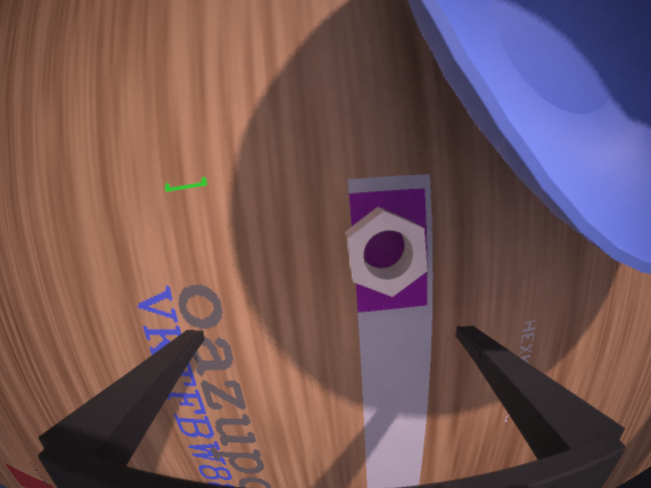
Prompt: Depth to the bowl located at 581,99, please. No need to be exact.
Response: 10 centimetres

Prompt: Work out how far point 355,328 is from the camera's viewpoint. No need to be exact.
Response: 13 centimetres

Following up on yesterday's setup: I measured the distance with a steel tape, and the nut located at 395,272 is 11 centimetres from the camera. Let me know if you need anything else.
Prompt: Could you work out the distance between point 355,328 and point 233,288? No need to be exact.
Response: 5 centimetres

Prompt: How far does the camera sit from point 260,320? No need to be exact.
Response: 12 centimetres

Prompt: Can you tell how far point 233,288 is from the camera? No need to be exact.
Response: 12 centimetres

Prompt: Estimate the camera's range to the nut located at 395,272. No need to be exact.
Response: 11 centimetres

